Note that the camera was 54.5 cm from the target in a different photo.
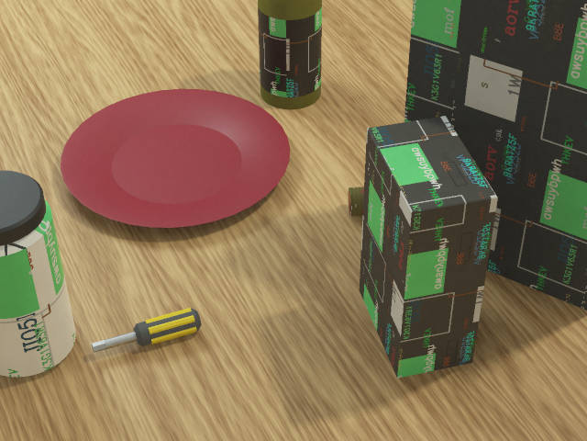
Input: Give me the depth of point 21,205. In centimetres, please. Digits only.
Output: 73.6
